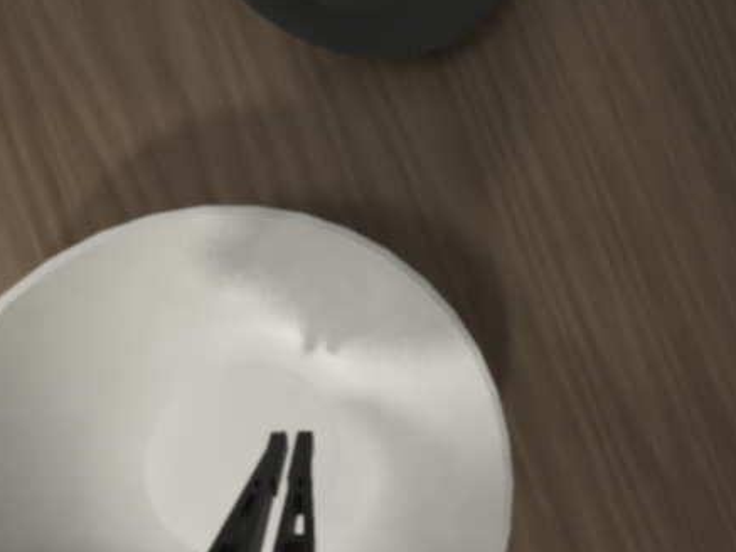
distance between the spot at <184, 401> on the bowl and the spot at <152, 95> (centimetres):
13.6
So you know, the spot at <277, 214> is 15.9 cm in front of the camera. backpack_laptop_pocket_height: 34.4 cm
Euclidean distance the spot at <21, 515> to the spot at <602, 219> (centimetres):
28.5
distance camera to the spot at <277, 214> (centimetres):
15.9
